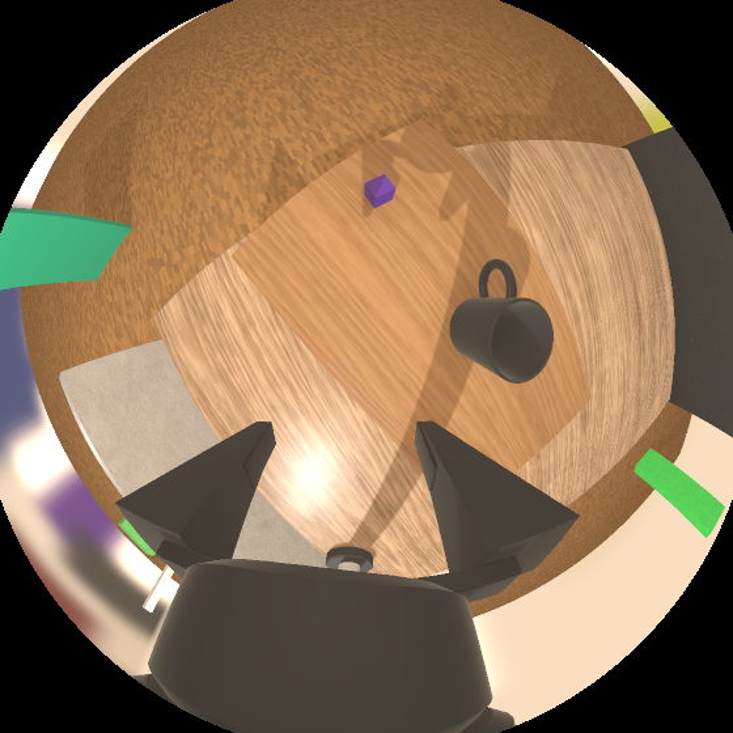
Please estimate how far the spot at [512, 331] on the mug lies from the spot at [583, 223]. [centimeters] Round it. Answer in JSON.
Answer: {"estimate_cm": 25}
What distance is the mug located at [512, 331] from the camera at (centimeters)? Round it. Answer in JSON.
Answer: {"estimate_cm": 23}
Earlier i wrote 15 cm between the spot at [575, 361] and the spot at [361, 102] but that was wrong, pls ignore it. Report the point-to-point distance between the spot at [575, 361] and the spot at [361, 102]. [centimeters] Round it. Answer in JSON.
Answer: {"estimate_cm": 132}
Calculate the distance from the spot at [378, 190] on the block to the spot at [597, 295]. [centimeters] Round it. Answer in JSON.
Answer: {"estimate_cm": 36}
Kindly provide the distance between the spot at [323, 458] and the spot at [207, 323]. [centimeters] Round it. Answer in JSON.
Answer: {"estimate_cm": 23}
